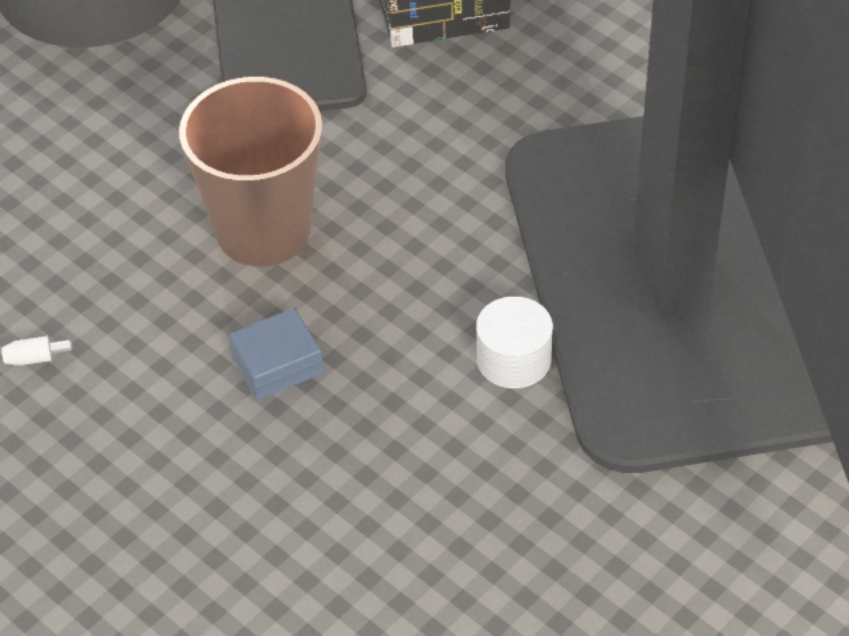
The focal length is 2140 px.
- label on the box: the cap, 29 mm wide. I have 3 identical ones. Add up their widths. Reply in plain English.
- That comes to 87 mm.
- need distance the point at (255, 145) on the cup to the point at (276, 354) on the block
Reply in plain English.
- Measured in 3D, the distance from the point at (255, 145) on the cup to the point at (276, 354) on the block is 101 mm.
